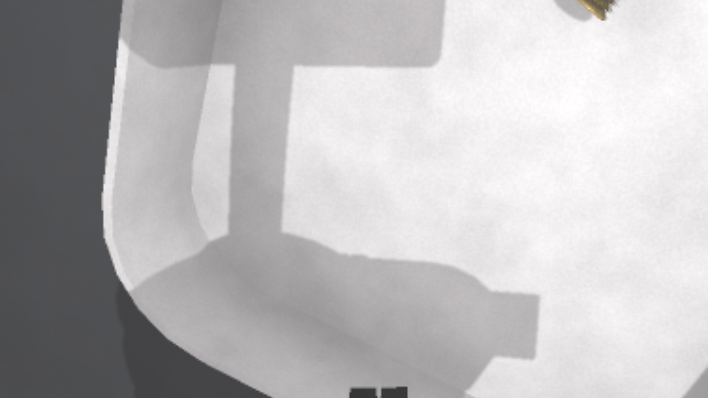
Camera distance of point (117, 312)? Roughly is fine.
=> 28 cm
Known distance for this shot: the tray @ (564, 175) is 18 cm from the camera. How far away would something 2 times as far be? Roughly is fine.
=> 36 cm
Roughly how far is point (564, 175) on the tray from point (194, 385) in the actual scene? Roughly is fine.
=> 20 cm
